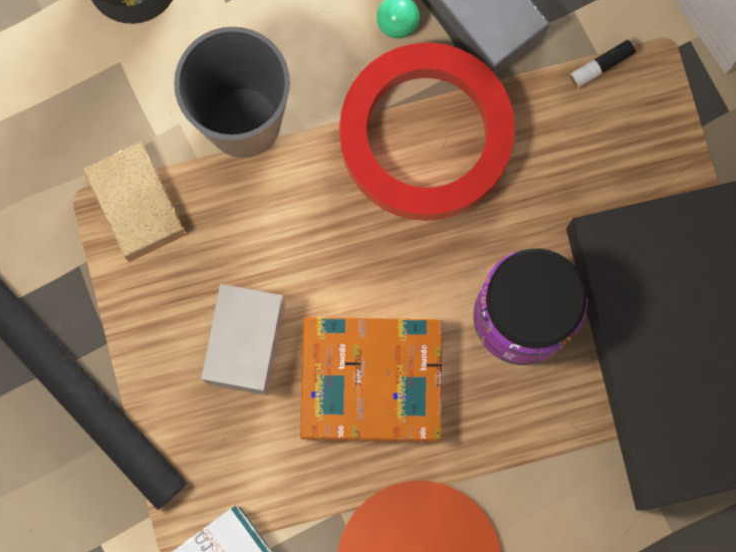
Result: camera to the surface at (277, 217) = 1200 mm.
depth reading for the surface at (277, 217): 1200 mm.
